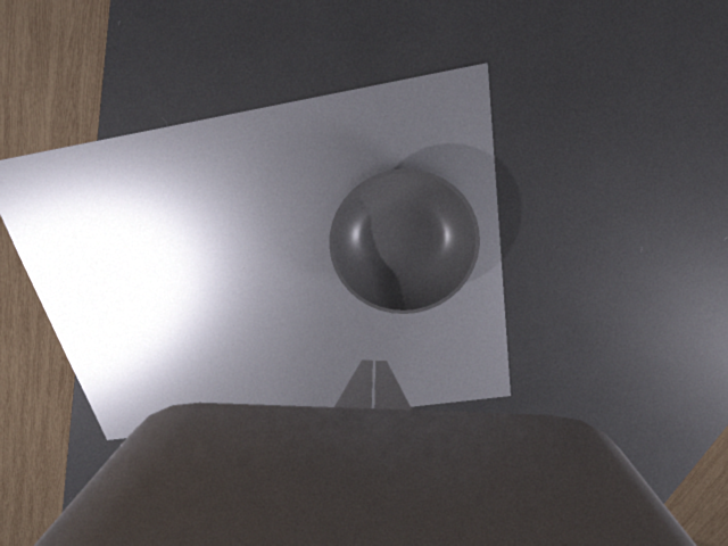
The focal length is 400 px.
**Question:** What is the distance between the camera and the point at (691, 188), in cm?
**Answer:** 29.5

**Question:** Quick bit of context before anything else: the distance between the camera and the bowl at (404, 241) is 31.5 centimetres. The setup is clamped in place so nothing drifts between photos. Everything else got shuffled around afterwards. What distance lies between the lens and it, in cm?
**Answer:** 31.5

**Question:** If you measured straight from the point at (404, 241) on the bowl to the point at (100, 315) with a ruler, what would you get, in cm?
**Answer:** 27.6

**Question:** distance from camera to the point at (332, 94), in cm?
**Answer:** 28.6

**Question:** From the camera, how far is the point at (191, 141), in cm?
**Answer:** 30.3

